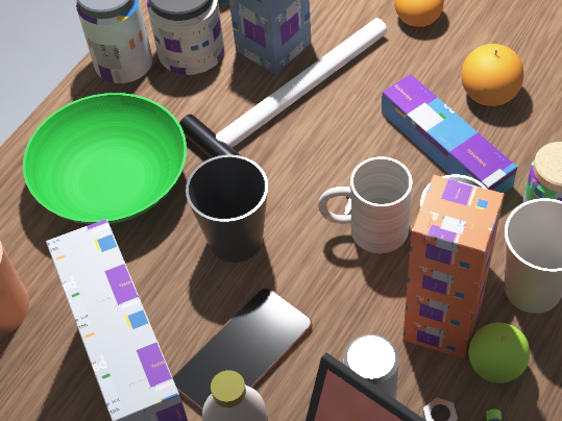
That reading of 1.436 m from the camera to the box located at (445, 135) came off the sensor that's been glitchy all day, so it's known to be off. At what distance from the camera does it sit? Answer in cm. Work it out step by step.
True span ≈ 6.0 cm
Edge pixels: (431, 158), (463, 120)
Apparent span = √((463 − 431)² + (158 − 120)²) = 50 px
Focal length ≈ 1050 px
Distance = focal length × true span ÷ apparent span = 1050 × 6.0 ÷ 50 = 126.0 cm
